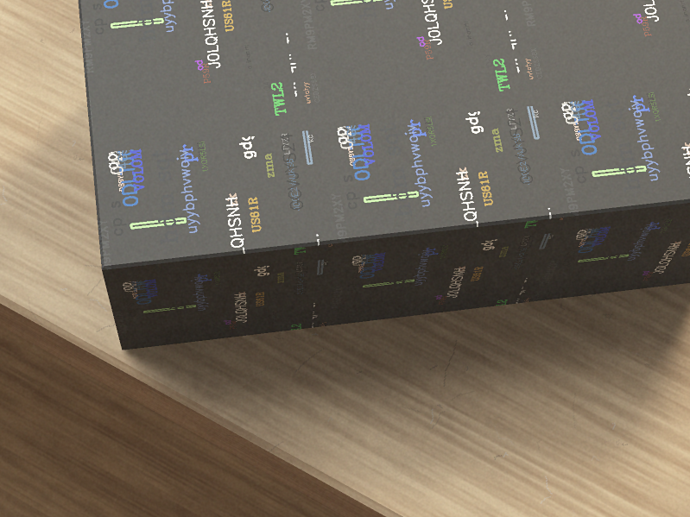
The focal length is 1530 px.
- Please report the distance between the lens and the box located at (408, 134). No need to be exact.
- 43 cm.
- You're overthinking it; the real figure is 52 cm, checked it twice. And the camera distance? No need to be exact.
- 52 cm.
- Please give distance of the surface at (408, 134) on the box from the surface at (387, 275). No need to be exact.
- 5 cm.
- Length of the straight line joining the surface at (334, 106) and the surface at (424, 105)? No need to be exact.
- 3 cm.
